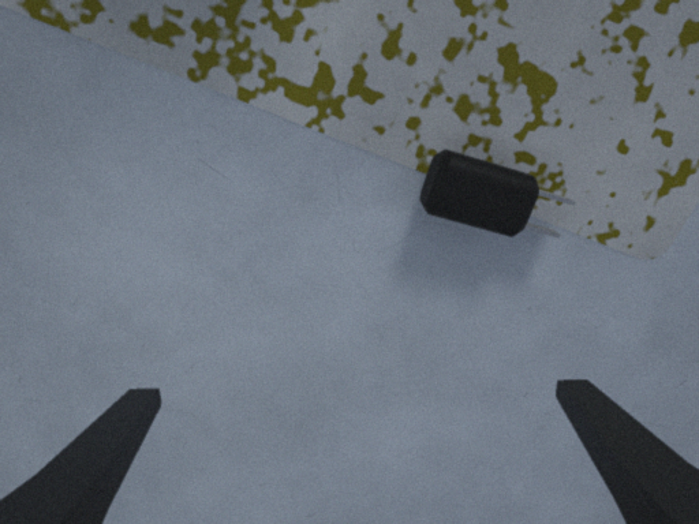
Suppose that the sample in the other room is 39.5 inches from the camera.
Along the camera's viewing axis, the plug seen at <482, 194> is 6.9 inches out.
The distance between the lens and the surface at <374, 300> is 8.1 inches.
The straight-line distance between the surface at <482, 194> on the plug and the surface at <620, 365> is 4.3 inches.
